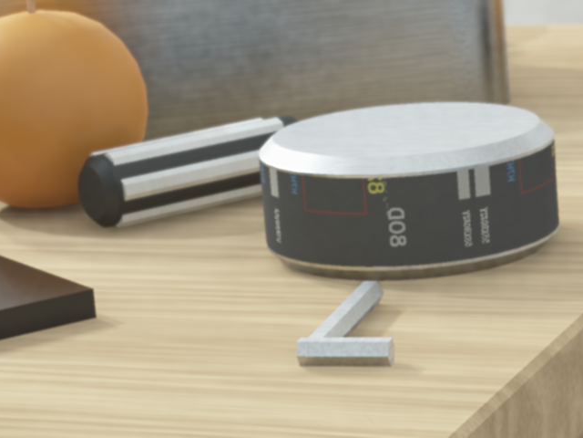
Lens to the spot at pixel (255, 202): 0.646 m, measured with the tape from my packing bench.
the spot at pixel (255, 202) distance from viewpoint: 0.646 m
